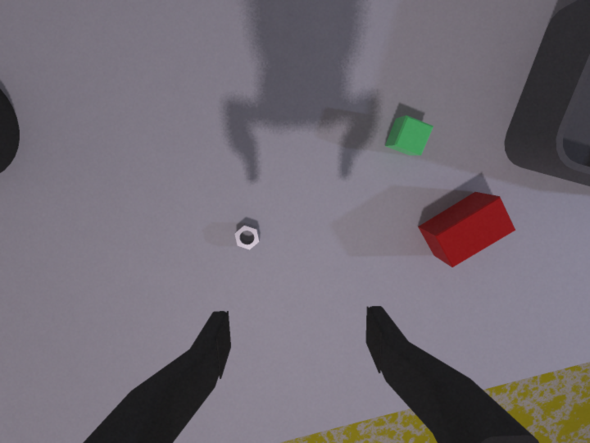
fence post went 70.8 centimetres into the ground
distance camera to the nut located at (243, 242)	25.8 centimetres.
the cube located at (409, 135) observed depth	22.8 centimetres.
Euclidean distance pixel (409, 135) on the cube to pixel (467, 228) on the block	8.9 centimetres.
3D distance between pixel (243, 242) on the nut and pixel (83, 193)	14.1 centimetres.
